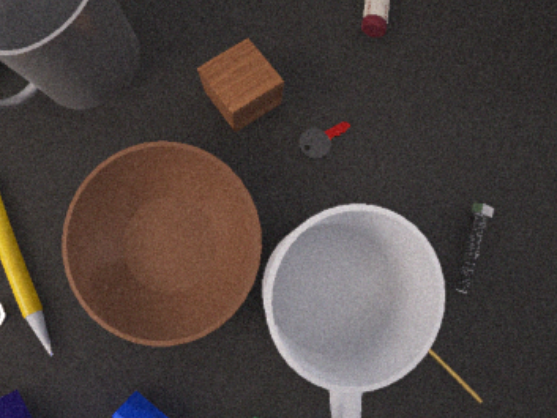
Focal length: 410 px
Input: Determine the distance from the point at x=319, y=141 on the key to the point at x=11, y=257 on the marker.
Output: Roughly 22.7 centimetres
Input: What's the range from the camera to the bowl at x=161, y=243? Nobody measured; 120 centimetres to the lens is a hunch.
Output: Roughly 25.6 centimetres
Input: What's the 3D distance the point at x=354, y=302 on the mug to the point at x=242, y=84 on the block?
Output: Roughly 15.3 centimetres
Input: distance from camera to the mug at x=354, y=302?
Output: Roughly 25.8 centimetres
